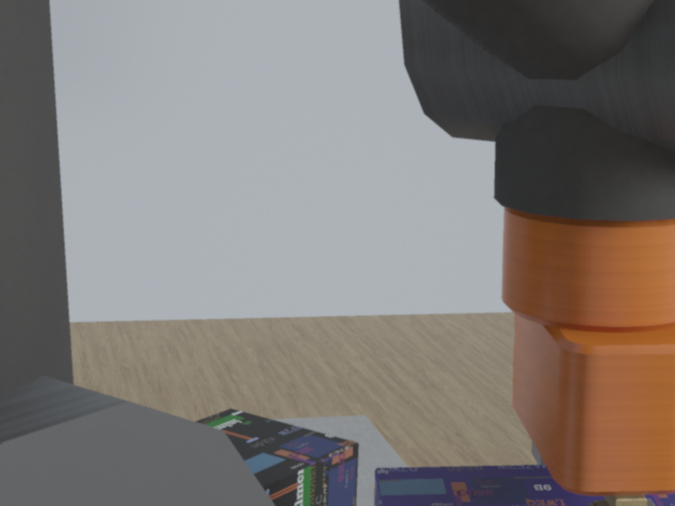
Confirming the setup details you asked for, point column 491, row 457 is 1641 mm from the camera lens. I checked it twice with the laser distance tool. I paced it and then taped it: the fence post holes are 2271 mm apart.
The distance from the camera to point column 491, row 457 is 1641 mm.
